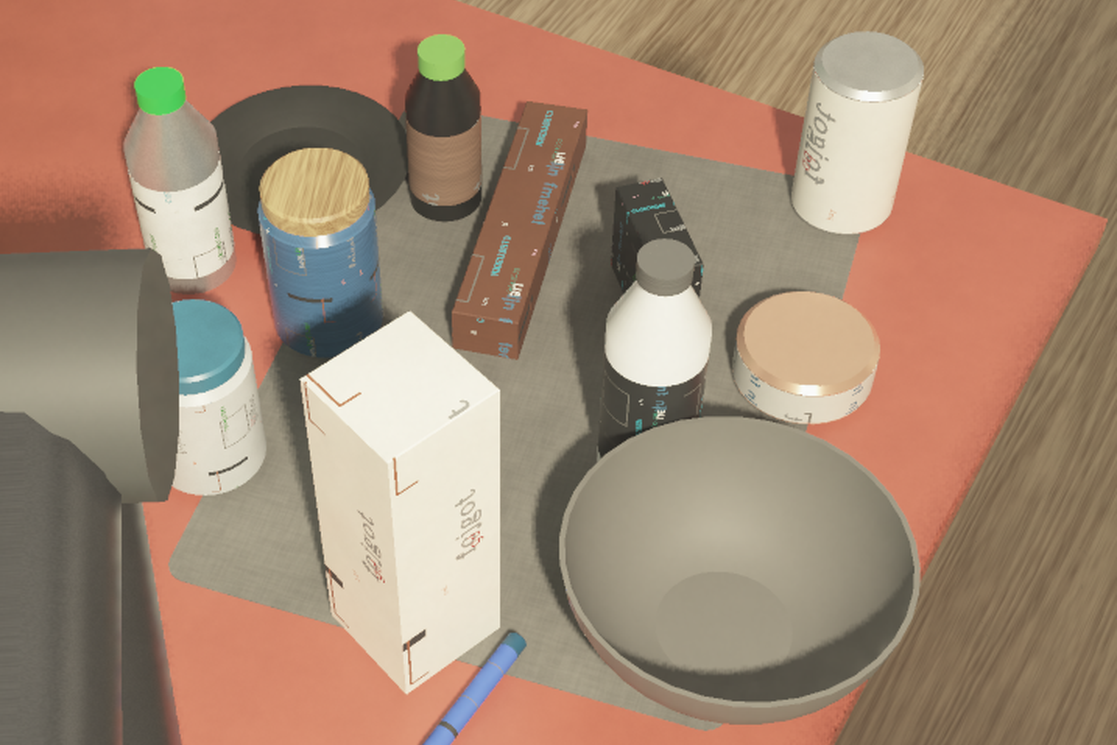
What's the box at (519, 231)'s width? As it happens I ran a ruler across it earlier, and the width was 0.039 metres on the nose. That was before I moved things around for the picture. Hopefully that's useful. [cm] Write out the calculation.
Physical size = 3.9 cm (given)
So the width is 3.9 cm.
